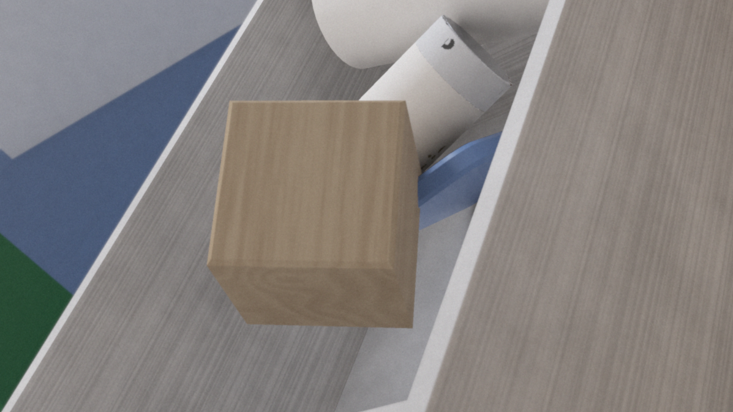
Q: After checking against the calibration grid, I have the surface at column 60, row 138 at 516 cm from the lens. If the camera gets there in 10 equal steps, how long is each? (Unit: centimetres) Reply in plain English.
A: That comes to 51.6 centimetres.
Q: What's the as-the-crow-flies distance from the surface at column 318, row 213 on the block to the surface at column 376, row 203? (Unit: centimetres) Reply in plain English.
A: The direct distance between the surface at column 318, row 213 on the block and the surface at column 376, row 203 works out to 1.7 centimetres.
